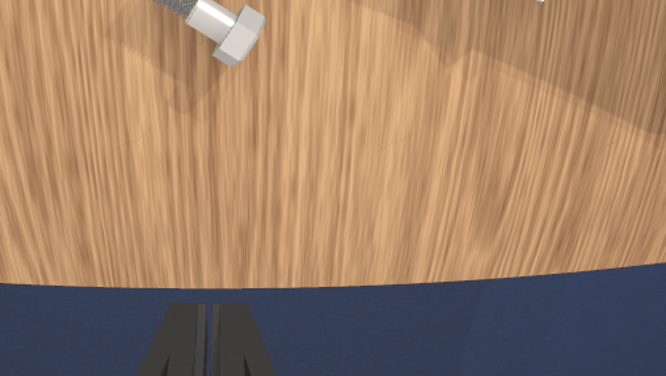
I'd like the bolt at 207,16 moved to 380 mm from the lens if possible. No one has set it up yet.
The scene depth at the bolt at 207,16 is 284 mm.
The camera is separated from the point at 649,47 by 362 mm.
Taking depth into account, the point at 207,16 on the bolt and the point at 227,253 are 176 mm apart.
